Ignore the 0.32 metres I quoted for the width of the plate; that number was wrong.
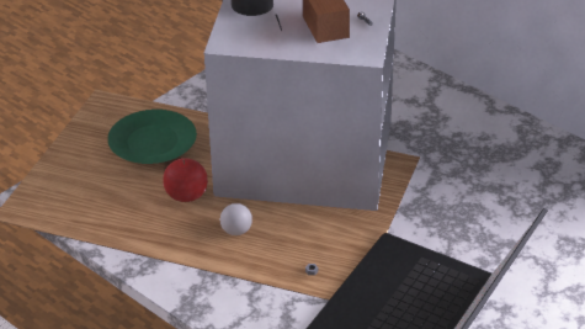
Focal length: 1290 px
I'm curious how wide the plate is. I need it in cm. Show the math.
Distance from the camera ≈ 250.9 cm
Edge pixels: (107, 136), (195, 136)
Size in pixels = 195 - 107 = 88 px
True size = distance from the camera · size in pixels / focal length = 250.9 · 88 / 1290 = 17.1 cm
